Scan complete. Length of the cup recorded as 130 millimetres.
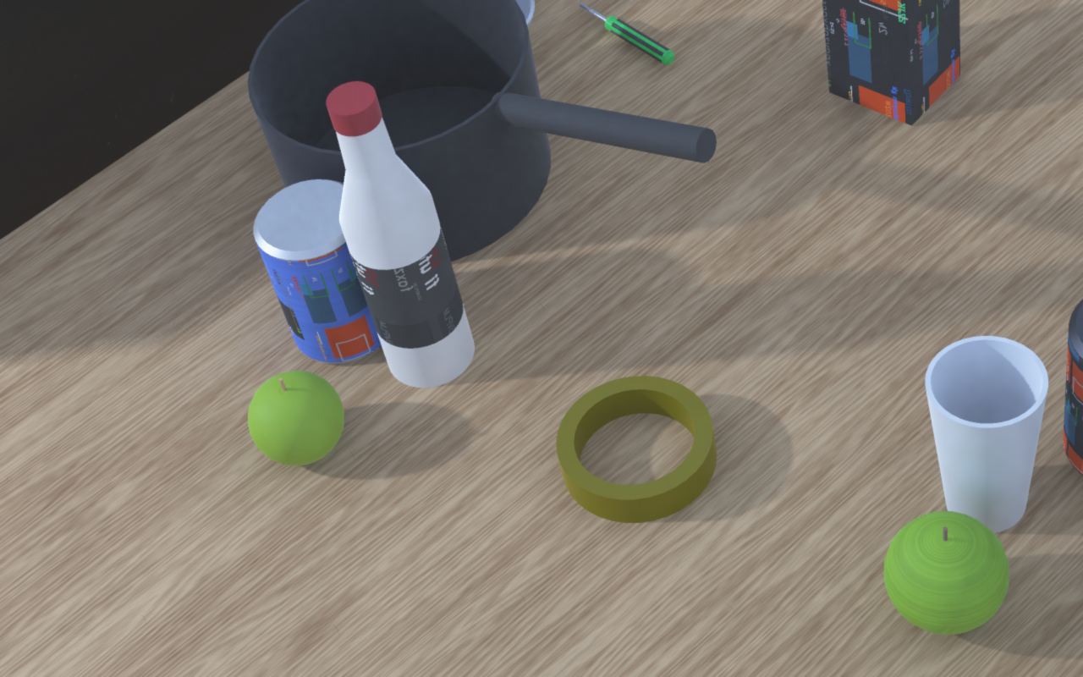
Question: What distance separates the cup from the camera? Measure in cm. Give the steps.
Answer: Real span ~ 13.0 cm (your figure)
Endpoints: (962, 513), (994, 337)
Span in the image = sqrt((994 - 962)**2 + (513 - 337)**2) = 179 px
Focal length ~ 1960 px
Distance = focal length * real span / span in the image = 1960 * 13.0 / 179 = 142.3 cm
